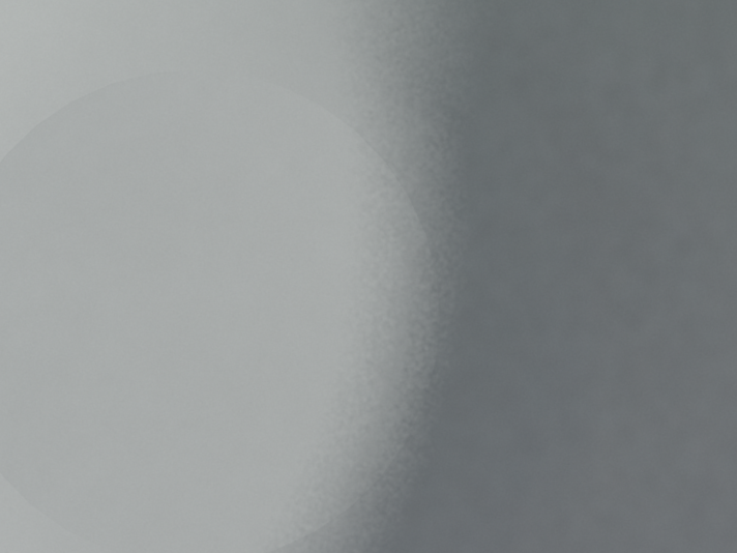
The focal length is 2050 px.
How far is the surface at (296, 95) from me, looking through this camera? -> 332 mm
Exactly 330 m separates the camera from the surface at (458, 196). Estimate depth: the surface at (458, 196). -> About 331 mm, going by the photo. Is 330 m a typo?
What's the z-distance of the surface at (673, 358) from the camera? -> 314 mm
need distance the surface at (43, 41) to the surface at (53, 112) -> 11 mm
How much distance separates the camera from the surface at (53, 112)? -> 330 mm
